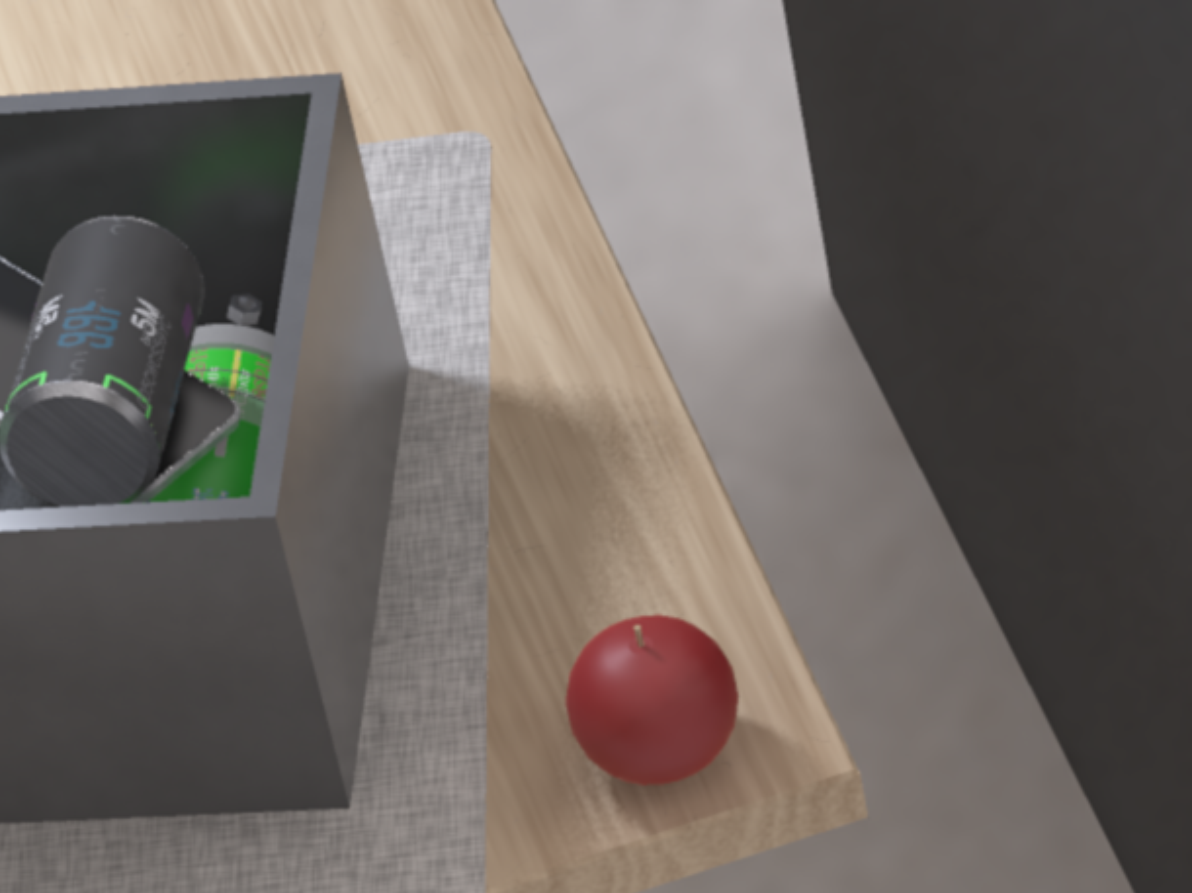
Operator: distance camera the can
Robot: 2.81 m
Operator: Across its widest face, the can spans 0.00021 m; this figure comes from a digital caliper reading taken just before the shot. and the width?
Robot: I think there's been a mix-up: it looks like 0.06 m, not 0.00021 m.
